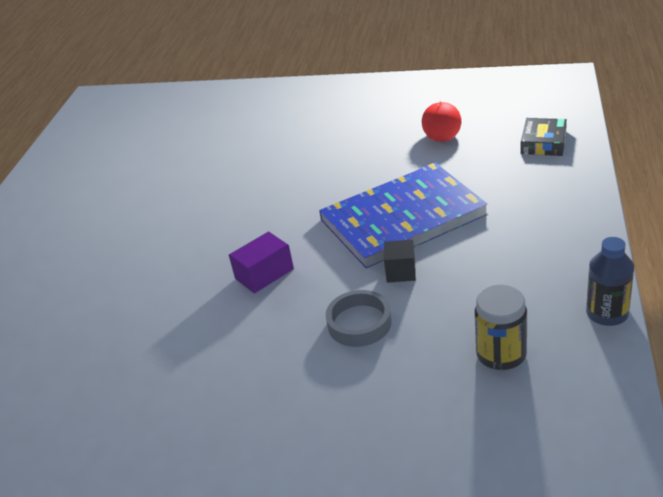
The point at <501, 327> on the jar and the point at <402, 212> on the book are 36.6 centimetres apart.
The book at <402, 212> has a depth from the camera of 136.1 centimetres.
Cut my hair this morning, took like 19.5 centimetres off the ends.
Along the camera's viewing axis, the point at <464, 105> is 164.9 centimetres out.
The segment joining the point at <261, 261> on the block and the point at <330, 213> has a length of 17.6 centimetres.
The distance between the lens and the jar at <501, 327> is 104.4 centimetres.
